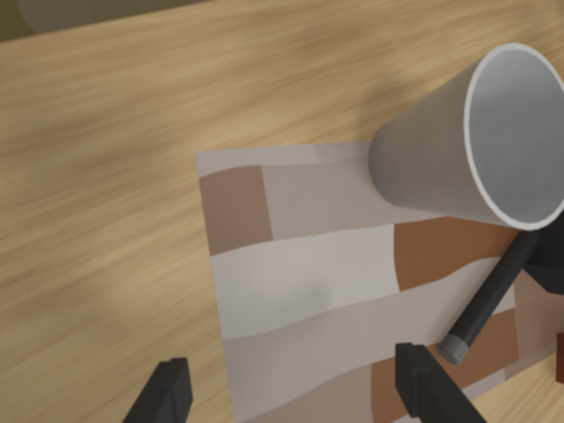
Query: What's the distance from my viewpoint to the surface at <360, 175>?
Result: Along the camera's viewing axis, the surface at <360, 175> is 8.2 inches out.
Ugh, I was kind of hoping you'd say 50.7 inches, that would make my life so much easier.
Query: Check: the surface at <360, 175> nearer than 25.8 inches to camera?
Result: yes
